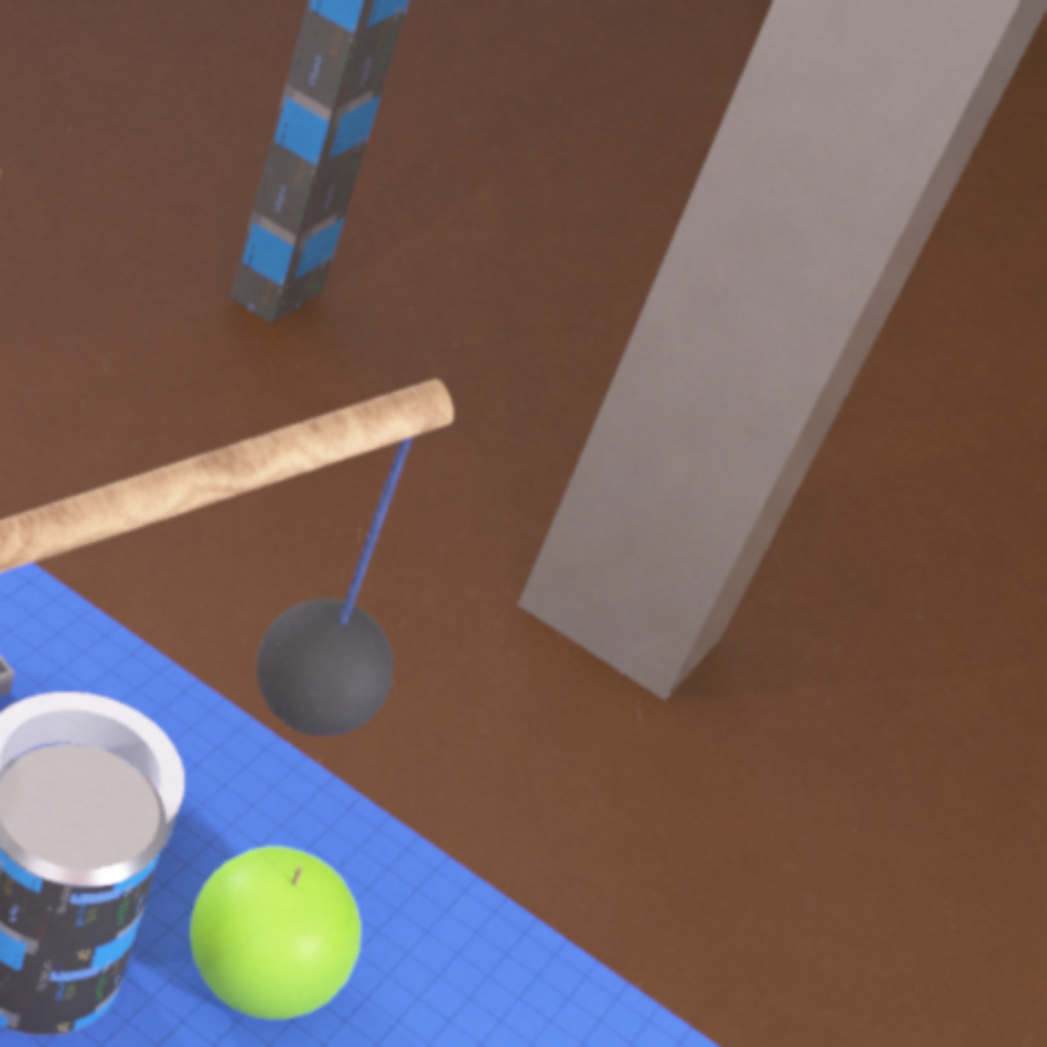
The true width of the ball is 4.3 cm.
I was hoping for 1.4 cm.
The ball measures 4.3 cm across.
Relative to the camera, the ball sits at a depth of 64.1 cm.
